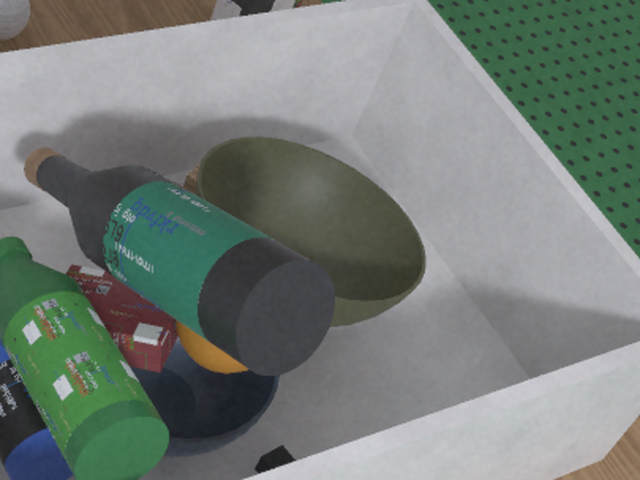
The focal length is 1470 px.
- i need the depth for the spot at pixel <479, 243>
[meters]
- About 1.28 m
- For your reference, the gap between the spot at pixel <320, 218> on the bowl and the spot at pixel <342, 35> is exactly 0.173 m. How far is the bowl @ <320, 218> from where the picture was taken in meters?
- About 1.321 m
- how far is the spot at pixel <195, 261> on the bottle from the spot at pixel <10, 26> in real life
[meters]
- About 0.53 m
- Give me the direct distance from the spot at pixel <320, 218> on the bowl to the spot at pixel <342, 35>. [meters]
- 0.173 m
